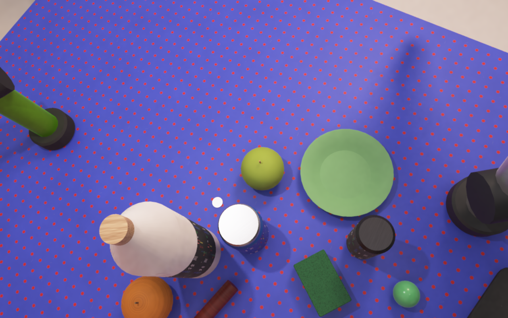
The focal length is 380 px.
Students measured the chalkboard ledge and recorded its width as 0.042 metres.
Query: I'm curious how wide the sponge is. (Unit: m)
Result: ~0.055 metres.
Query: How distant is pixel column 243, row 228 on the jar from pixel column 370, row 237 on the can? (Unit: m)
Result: ~0.179 metres.
